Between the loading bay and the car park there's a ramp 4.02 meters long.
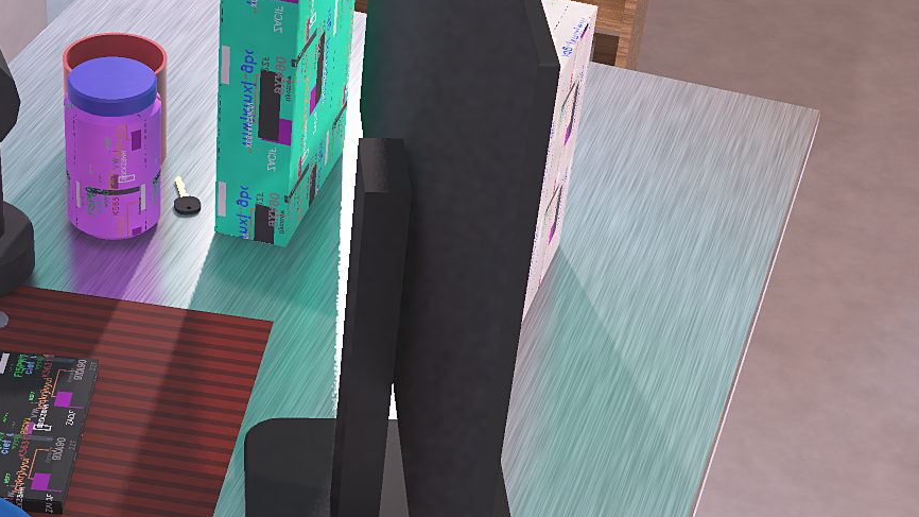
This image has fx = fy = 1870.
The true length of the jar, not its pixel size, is 0.14 meters.
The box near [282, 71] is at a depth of 1.35 meters.
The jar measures 0.07 meters across.
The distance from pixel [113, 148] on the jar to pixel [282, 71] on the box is 0.14 meters.
